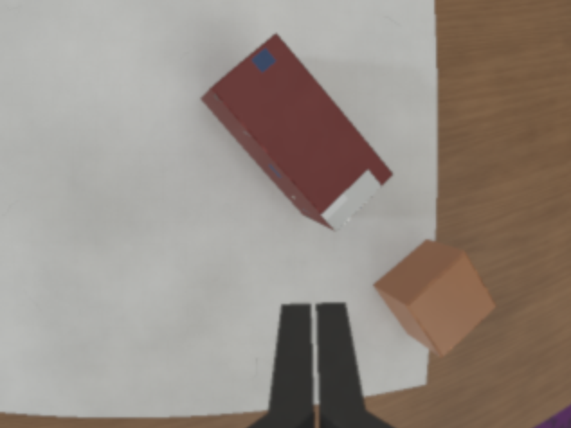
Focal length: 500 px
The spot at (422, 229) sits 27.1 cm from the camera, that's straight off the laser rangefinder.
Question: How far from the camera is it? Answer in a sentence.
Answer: It's 27.1 cm away.

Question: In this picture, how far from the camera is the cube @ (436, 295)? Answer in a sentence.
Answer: The depth is 23.3 cm.

